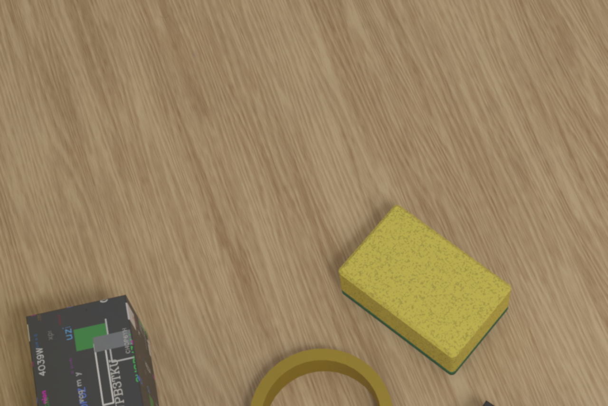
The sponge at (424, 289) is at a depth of 90.7 centimetres.
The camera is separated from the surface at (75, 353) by 86.9 centimetres.
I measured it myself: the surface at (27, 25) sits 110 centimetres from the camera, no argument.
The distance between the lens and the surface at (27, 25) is 110 centimetres.
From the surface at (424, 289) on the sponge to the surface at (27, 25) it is 38.6 centimetres.
